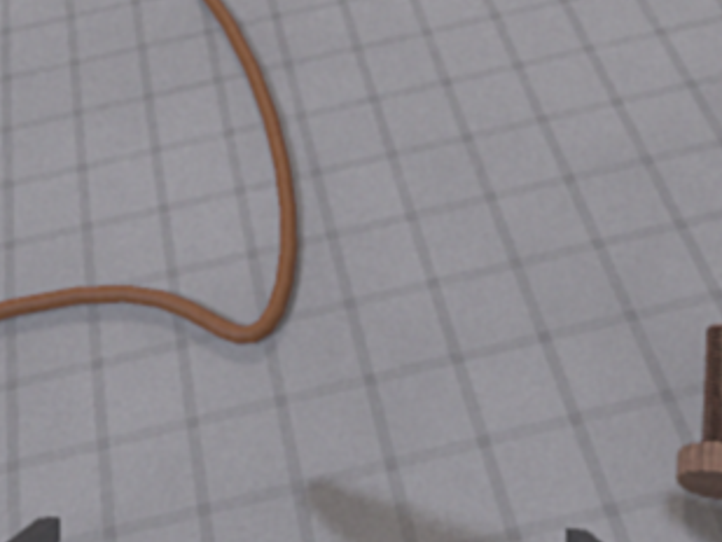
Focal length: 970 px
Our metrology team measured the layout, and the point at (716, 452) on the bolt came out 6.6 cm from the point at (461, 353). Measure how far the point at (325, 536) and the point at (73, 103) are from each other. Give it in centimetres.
~16.7 cm.
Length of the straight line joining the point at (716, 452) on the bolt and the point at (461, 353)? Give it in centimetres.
6.6 cm.
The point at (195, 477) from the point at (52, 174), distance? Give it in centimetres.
~11.3 cm.
